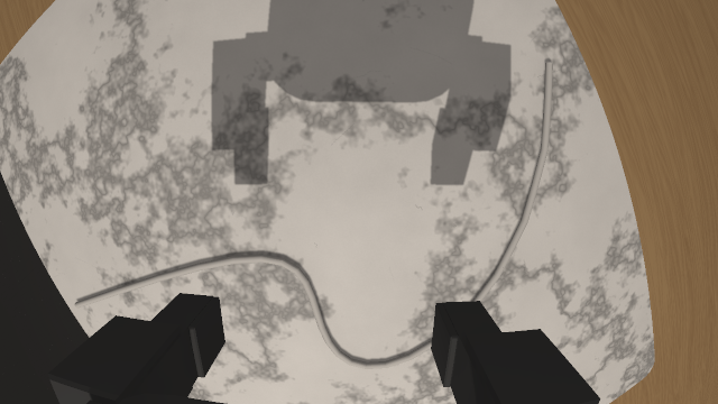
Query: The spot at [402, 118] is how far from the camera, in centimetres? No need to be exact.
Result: roughly 18 cm
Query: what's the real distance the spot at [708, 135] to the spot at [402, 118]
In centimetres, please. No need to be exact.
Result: roughly 24 cm
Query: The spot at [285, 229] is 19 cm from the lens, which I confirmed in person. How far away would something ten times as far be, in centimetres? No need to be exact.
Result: 190 cm
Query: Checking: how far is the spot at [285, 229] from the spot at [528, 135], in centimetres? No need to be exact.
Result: roughly 14 cm
